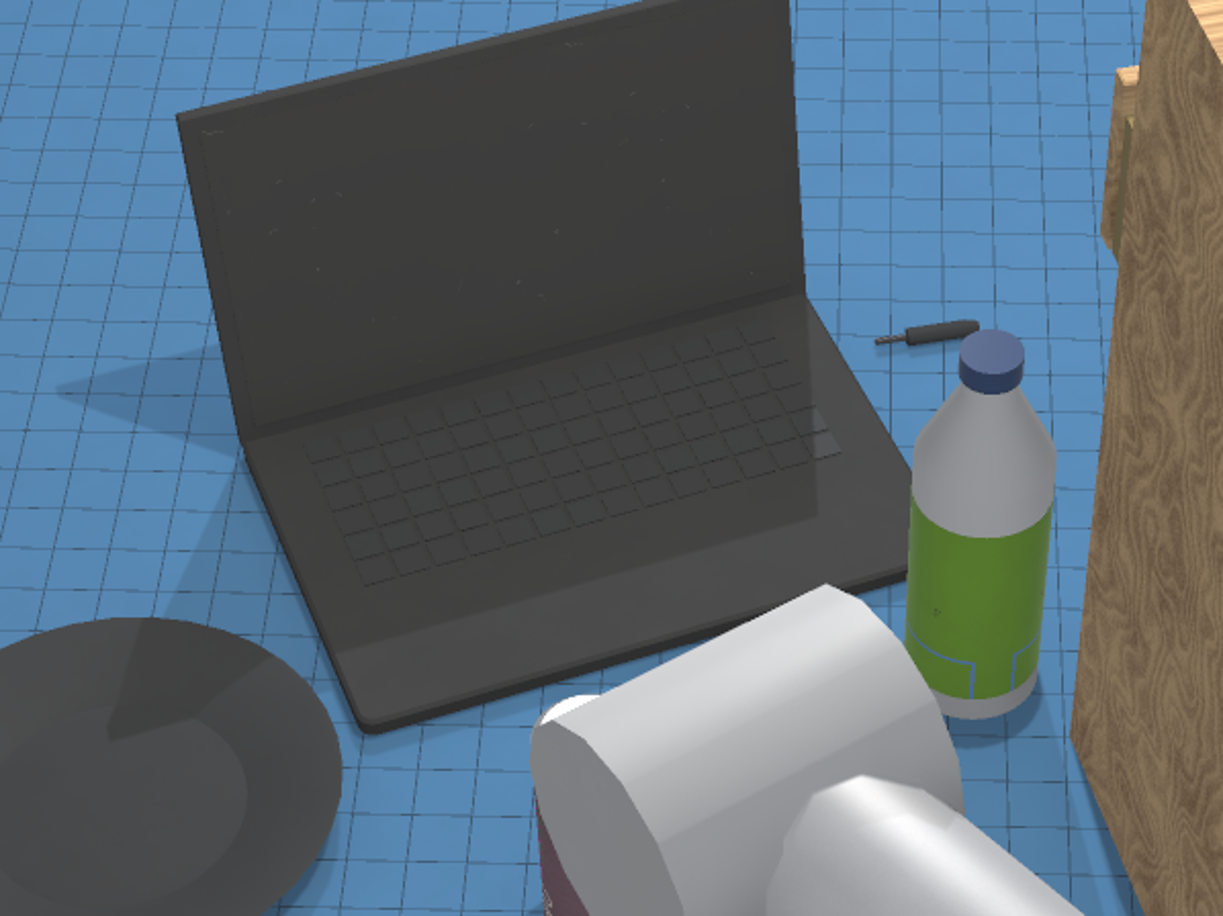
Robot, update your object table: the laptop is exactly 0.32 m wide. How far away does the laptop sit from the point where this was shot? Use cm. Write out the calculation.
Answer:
Actual size = 32.0 cm (your figure)
Edge pixels: (237, 433), (805, 292)
Size in pixels = sqrt((805 - 237)^2 + (433 - 292)^2) = 585 px
Focal length ≈ 3420 px
Distance = focal length * actual size / size in pixels = 3420 * 32.0 / 585 = 187.1 cm
